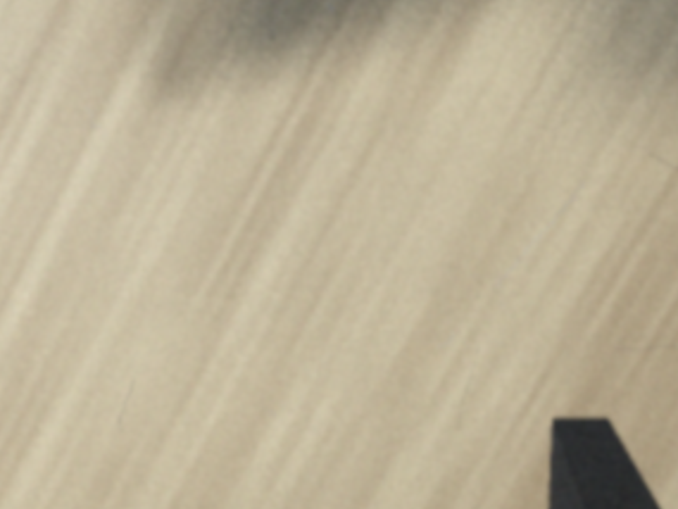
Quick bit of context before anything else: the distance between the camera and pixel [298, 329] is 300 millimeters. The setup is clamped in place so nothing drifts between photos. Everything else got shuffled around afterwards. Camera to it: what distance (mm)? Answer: 300
